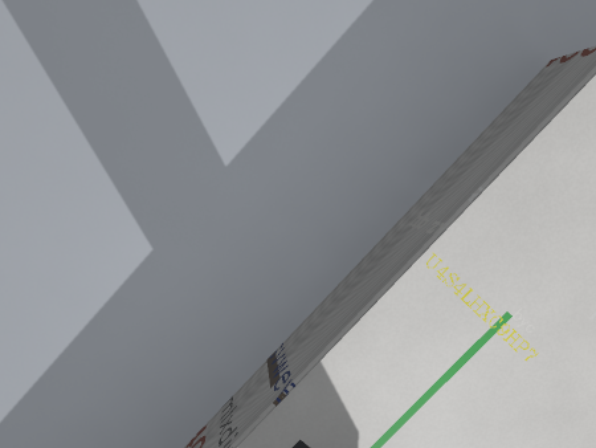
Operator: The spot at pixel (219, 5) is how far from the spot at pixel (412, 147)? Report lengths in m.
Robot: It comes to 0.064 metres.
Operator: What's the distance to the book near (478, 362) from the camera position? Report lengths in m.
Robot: Close to 0.125 metres.
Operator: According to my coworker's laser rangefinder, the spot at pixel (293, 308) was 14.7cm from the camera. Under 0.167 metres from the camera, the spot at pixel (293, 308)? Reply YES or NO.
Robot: YES
